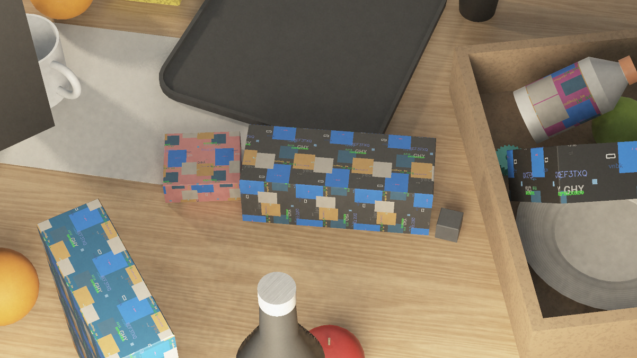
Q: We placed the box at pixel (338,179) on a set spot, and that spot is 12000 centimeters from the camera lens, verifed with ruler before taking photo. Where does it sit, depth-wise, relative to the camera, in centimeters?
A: It looks closer to 130.7 centimeters, so I'd double-check that 12000 centimeters.
